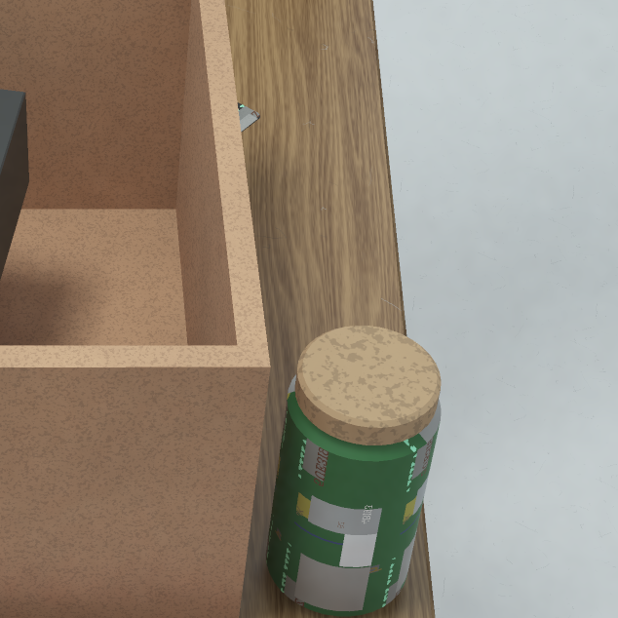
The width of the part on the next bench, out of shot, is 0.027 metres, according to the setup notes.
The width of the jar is 0.064 metres.
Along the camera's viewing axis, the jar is 0.87 metres out.
